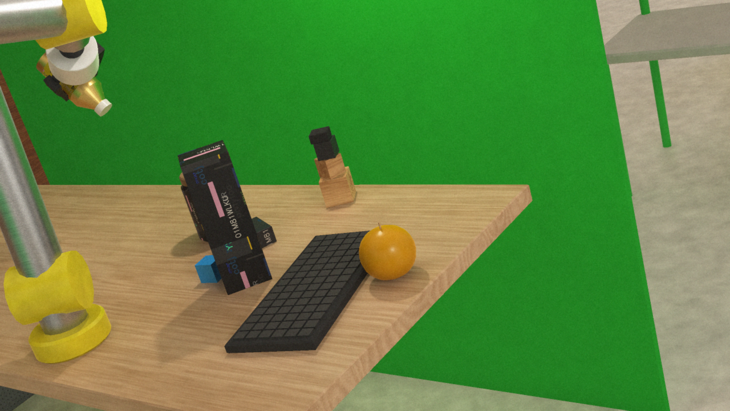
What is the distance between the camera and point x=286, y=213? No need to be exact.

Around 160 cm.

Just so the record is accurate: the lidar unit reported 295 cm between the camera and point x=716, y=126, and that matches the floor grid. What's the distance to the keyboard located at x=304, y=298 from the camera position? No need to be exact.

The camera is 116 cm from the keyboard located at x=304, y=298.

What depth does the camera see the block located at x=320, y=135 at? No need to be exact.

The camera is 142 cm from the block located at x=320, y=135.

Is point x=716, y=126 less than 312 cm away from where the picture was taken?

yep

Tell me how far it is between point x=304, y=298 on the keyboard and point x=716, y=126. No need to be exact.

218 cm

